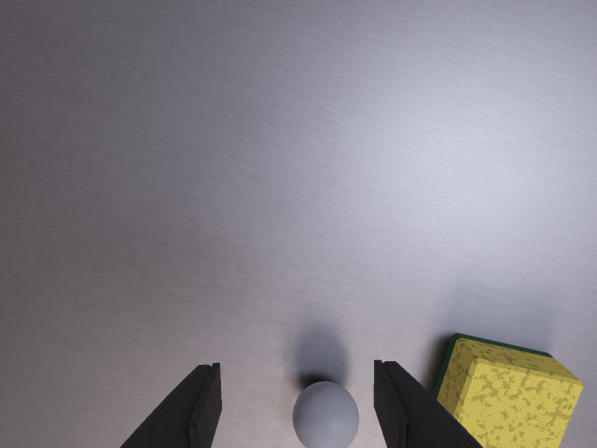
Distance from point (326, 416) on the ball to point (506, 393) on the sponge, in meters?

0.101 m

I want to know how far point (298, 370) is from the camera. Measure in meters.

0.261 m

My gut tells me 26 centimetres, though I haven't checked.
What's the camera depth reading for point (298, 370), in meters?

0.261 m

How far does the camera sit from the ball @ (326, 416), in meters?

0.228 m

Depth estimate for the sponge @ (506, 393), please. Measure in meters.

0.227 m

